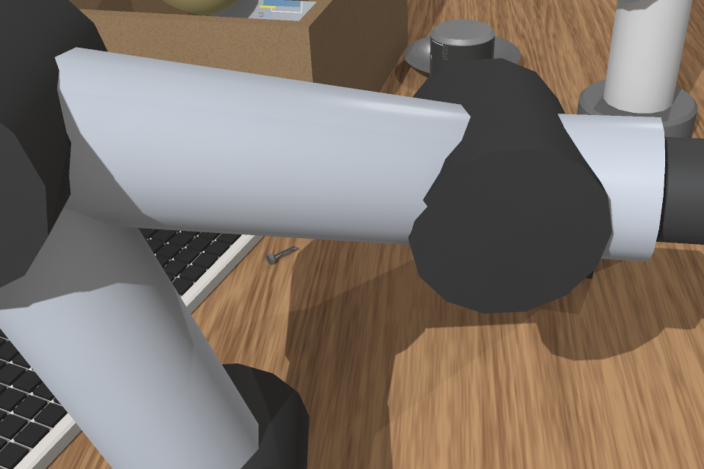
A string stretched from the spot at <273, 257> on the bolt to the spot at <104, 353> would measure 39.8 cm.
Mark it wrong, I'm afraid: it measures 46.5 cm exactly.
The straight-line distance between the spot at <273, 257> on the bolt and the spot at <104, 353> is 46.5 cm.
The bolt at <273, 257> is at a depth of 81.8 cm.
